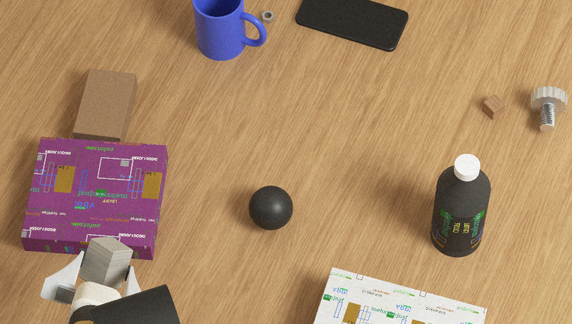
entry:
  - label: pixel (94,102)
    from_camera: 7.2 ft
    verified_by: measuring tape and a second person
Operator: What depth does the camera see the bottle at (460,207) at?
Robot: The depth is 6.5 ft.
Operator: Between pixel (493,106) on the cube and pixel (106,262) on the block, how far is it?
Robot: It comes to 2.1 ft.
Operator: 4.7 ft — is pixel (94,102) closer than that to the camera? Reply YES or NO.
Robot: NO
